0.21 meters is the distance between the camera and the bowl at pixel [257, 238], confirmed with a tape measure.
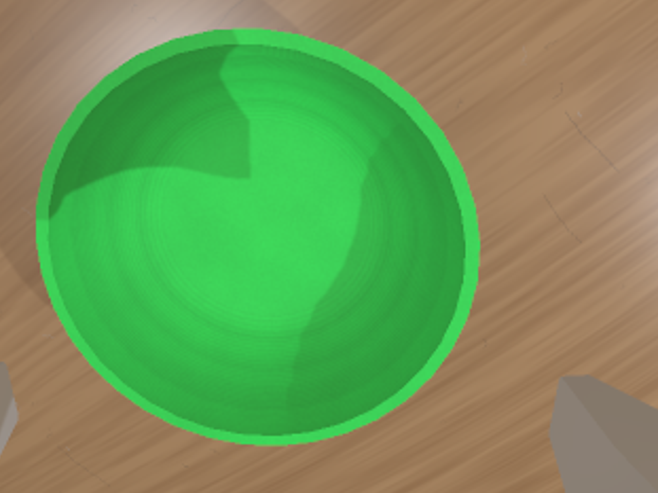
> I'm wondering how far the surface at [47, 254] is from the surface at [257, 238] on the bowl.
0.062 meters.
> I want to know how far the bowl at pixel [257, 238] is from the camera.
0.21 meters.
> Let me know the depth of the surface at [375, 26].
0.19 meters.
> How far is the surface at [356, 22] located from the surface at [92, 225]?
0.096 meters.
